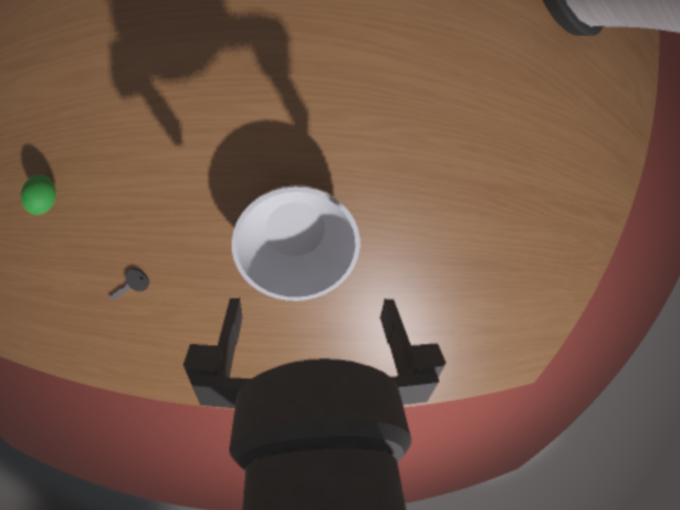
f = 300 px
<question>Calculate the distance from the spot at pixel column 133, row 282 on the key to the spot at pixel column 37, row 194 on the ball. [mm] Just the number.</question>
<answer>117</answer>
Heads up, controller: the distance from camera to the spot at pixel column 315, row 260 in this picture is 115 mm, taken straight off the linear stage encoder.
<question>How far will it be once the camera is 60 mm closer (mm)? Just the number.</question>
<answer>55</answer>
